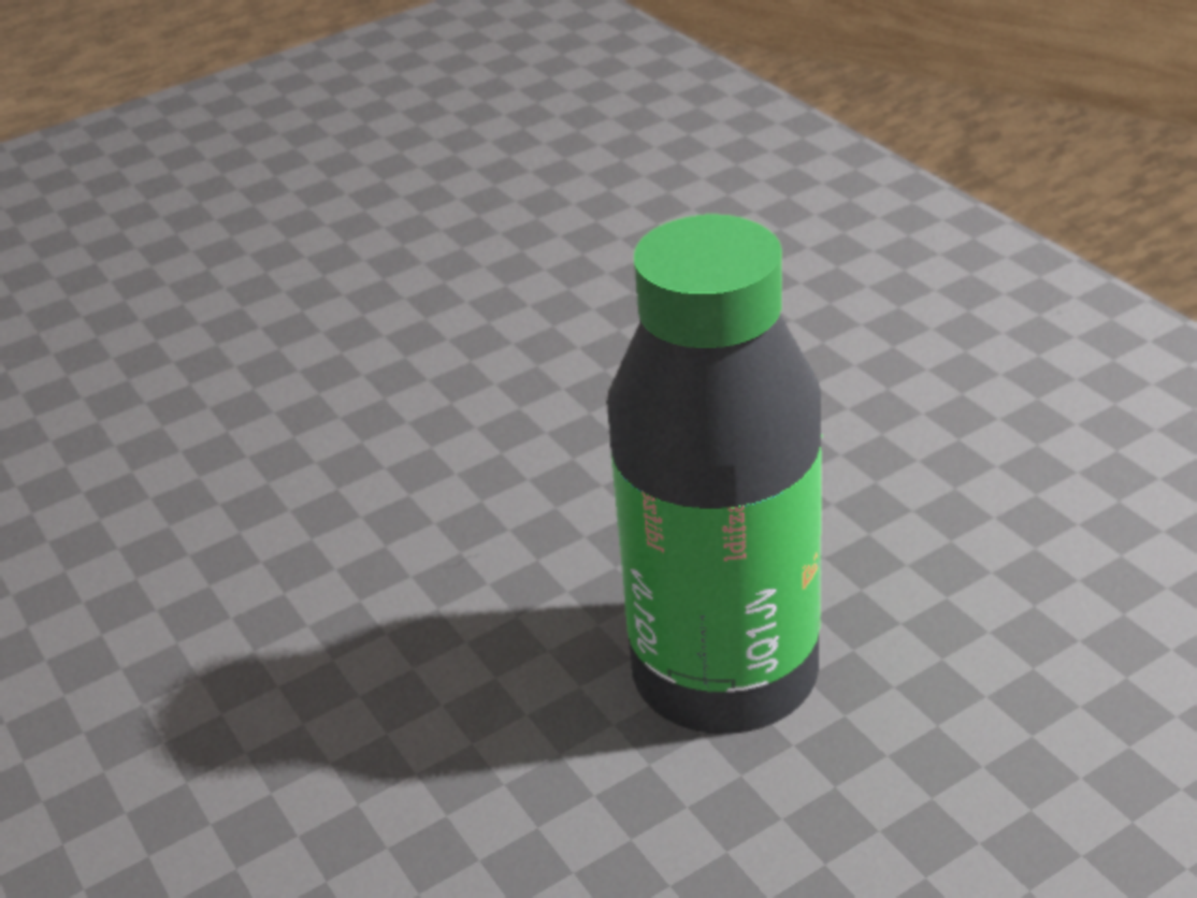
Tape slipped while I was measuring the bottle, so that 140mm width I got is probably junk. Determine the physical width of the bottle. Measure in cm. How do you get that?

Distance: about 35.3 cm
Edges: (614, 474), (820, 474)
Span in the image = 820 - 614 = 206 px
Focal length: about 1630 px
Real span = distance * span in the image / focal length = 35.3 * 206 / 1630 = 4.5 cm
